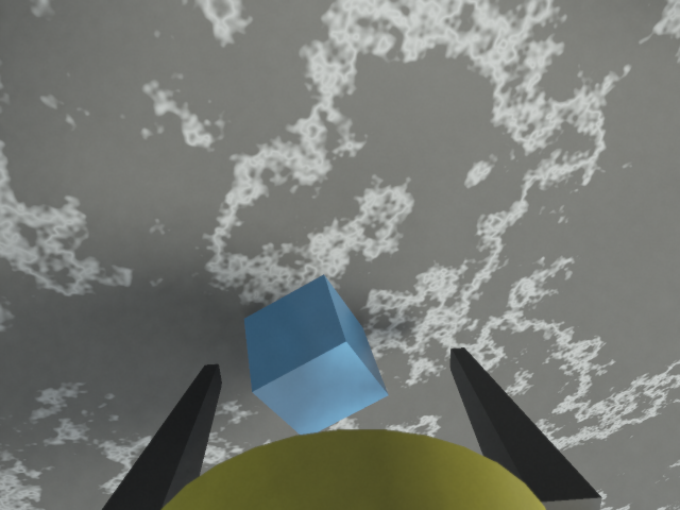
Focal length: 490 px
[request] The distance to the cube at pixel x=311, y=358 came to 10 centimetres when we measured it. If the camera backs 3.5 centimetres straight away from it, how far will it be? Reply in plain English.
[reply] That comes to 13.5 centimetres.
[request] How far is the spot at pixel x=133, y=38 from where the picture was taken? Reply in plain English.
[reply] That's 7.9 centimetres.
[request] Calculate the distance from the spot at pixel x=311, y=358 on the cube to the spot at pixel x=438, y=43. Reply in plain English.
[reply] 6.5 centimetres
